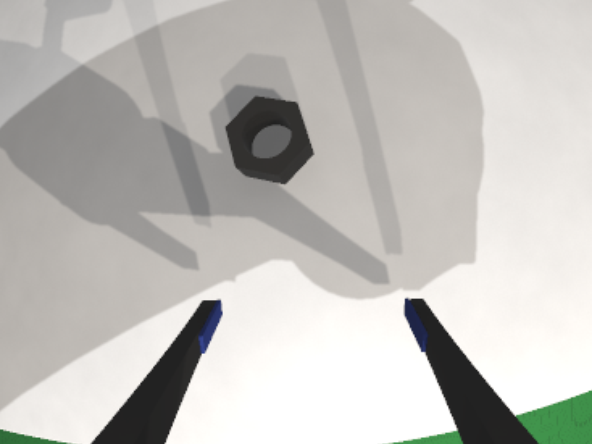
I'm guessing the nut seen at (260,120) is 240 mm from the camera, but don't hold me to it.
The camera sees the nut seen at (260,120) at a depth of 200 mm.
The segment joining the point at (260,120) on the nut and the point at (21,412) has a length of 265 mm.
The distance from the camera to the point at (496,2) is 201 mm.
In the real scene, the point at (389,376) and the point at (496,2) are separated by 234 mm, point to point.
